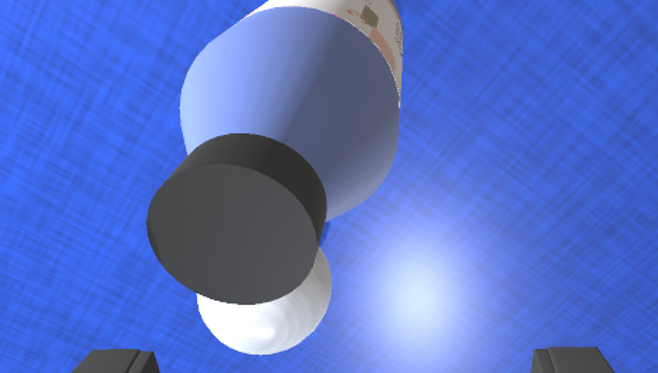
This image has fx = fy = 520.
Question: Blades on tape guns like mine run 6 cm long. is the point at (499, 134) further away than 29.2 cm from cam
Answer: No.

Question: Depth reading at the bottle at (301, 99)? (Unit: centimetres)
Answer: 11.1 cm.

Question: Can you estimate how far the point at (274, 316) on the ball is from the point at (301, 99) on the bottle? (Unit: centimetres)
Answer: 15.4 cm.

